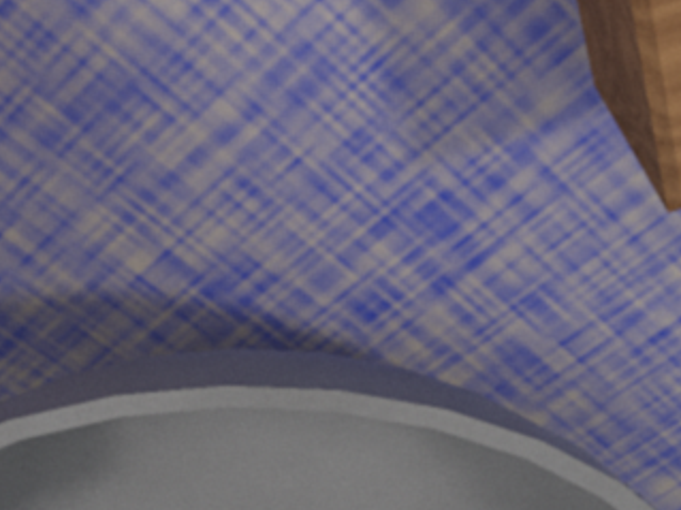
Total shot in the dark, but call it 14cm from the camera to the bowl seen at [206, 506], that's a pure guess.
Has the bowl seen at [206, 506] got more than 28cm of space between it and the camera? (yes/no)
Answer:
no
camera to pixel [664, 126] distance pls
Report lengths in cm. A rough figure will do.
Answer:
The camera is 11cm from pixel [664, 126].
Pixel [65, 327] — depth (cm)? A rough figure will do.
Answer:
Roughly 16cm.
